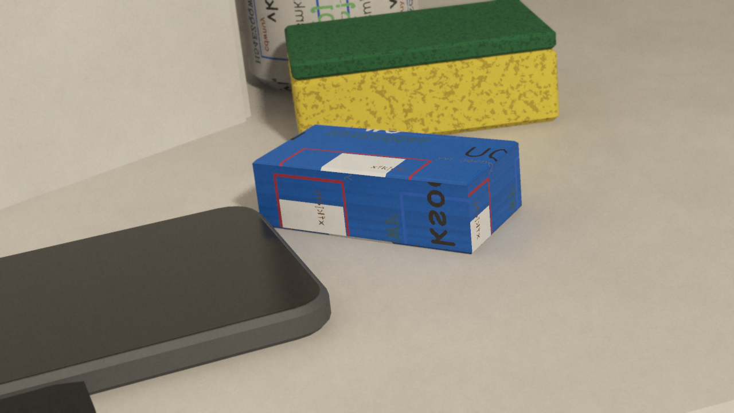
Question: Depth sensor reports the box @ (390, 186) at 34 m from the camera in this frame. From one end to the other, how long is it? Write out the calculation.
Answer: 34 m can't be right, so I'll go by the picture.
Distance ≈ 33.7 cm
Edges: (254, 177), (521, 199)
Apparent size = √((521 − 254)² + (199 − 177)²) = 268 px
Focal length ≈ 1180 px
Physical size = distance × apparent size ÷ focal length = 33.7 × 268 ÷ 1180 = 7.7 cm
